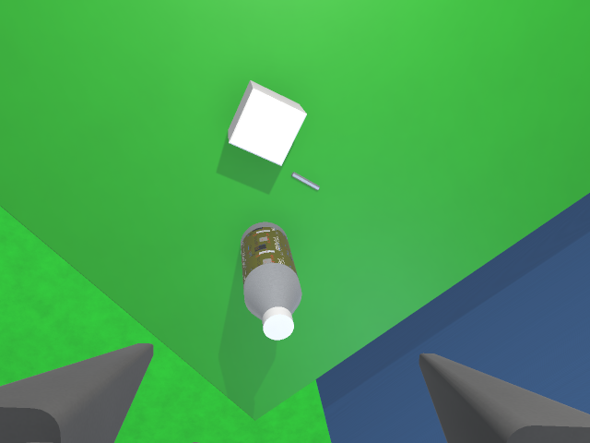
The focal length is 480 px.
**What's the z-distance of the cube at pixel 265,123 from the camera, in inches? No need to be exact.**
20in.

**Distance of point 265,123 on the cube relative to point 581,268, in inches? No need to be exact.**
29in.

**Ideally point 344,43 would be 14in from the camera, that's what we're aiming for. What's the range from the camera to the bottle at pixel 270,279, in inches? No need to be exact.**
19in.

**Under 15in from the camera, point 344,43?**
No.

